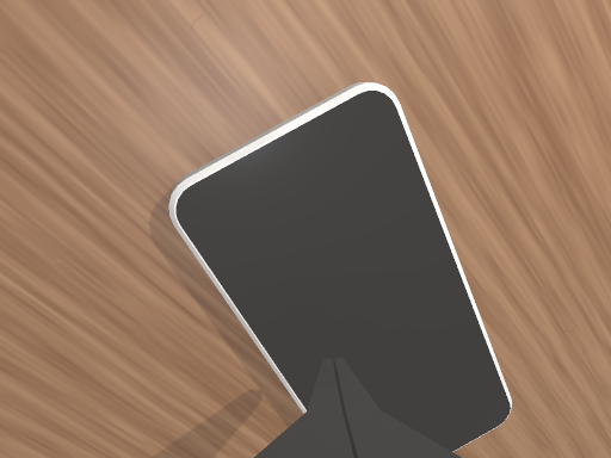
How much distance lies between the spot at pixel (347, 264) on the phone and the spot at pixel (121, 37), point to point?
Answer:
about 9.2 cm
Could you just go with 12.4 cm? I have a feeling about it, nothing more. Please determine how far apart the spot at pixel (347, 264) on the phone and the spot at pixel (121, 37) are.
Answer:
about 9.2 cm
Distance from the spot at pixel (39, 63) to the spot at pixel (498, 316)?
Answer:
about 17.6 cm
